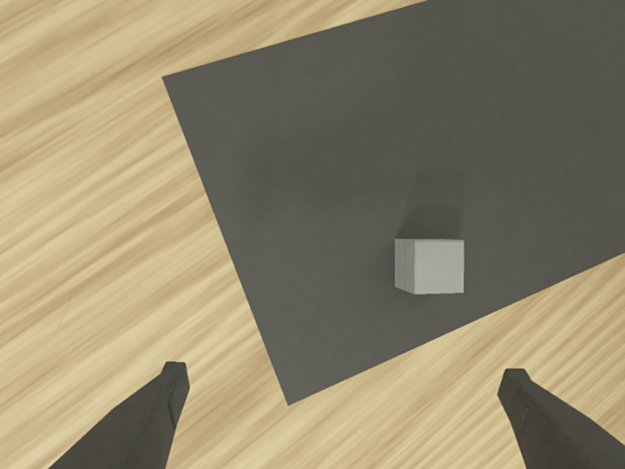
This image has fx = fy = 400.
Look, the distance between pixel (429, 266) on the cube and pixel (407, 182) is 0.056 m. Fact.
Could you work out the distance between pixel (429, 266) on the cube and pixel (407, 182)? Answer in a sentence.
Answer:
It comes to 0.056 m.
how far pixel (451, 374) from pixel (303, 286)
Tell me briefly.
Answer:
0.111 m
